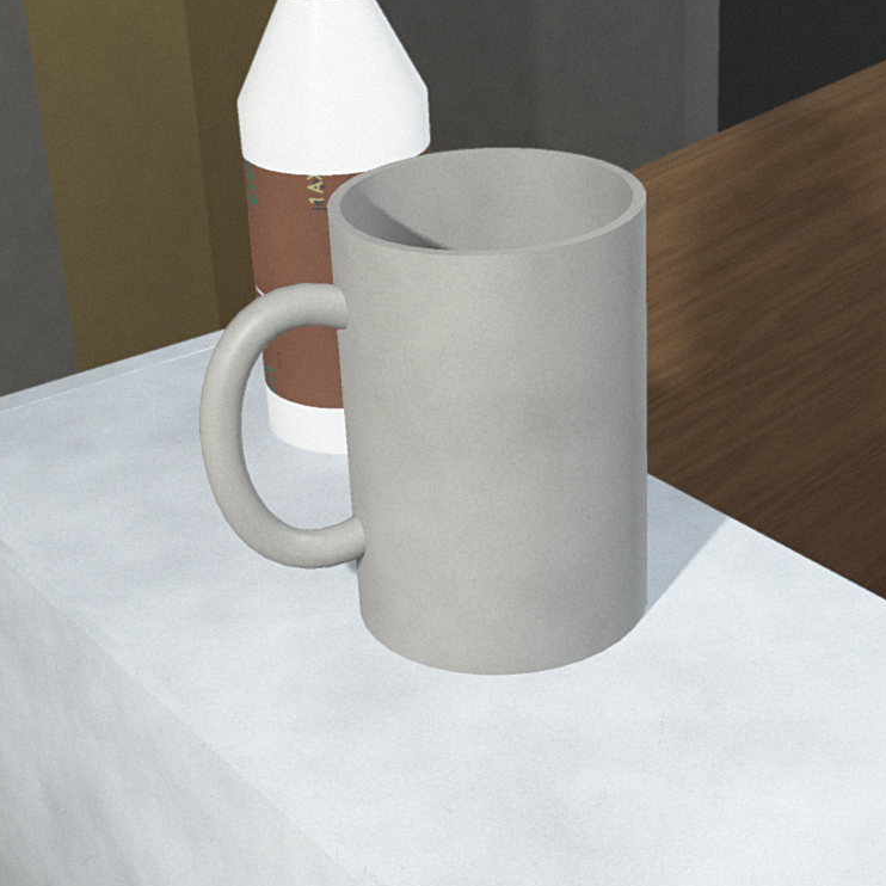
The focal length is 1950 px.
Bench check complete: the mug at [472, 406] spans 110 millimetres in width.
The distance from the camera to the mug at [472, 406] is 460 millimetres.
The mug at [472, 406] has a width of 110 millimetres.
